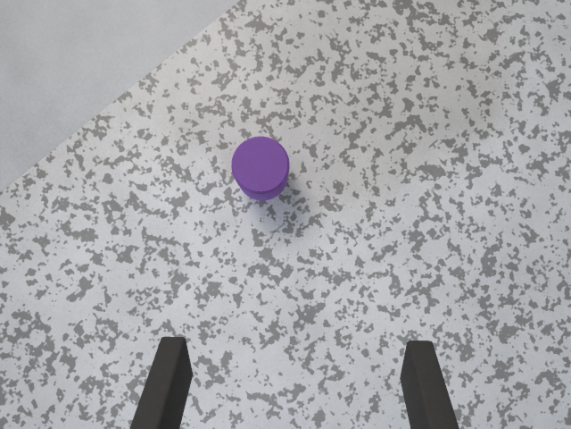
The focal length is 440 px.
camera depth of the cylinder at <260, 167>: 189mm
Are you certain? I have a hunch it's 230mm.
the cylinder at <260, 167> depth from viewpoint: 189mm
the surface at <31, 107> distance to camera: 221mm
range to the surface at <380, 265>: 218mm
